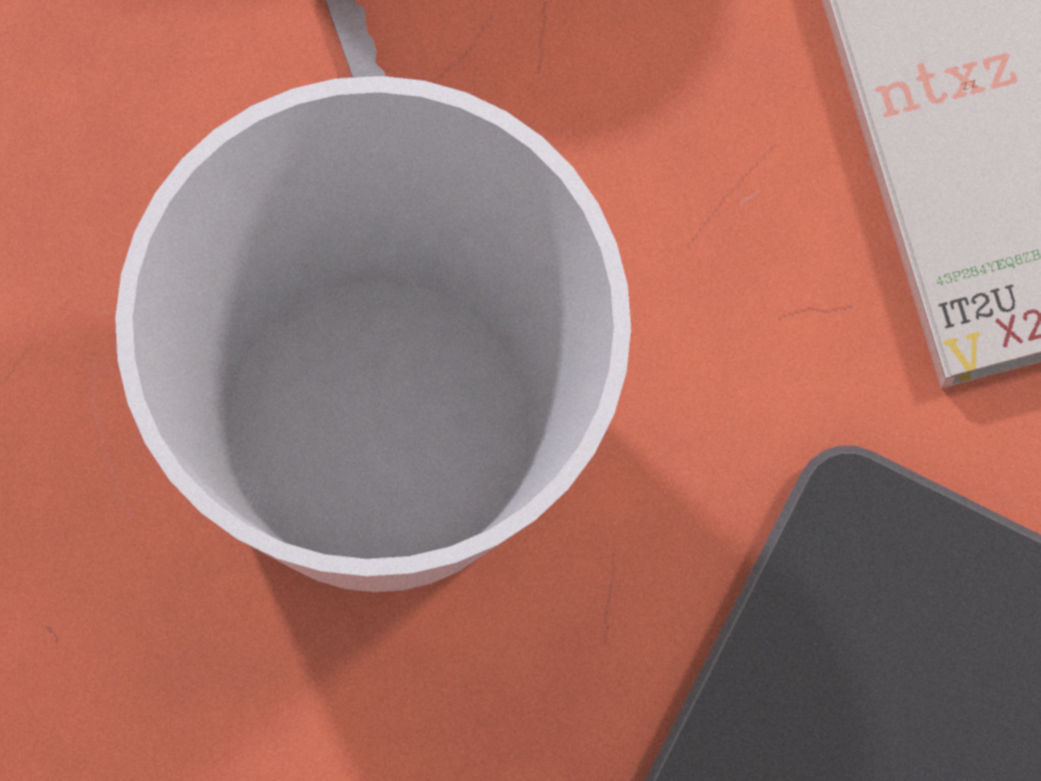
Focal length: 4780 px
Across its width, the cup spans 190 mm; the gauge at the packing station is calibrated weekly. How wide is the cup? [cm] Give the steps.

True size ≈ 19.0 cm, as given
No estimate is needed, so the answer is 19.0 cm.
